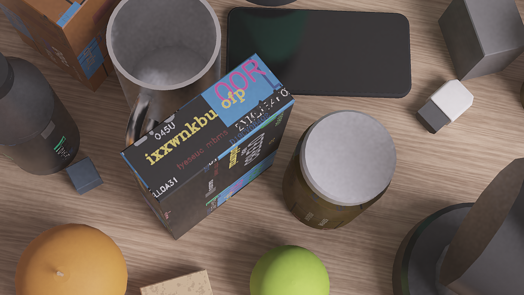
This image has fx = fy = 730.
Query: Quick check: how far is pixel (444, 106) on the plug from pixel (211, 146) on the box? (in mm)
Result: 248
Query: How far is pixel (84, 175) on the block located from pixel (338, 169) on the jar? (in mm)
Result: 198
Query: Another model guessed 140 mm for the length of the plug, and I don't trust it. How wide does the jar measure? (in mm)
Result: 64
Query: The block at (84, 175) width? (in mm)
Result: 20
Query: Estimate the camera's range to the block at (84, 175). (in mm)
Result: 539
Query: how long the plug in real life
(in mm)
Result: 45
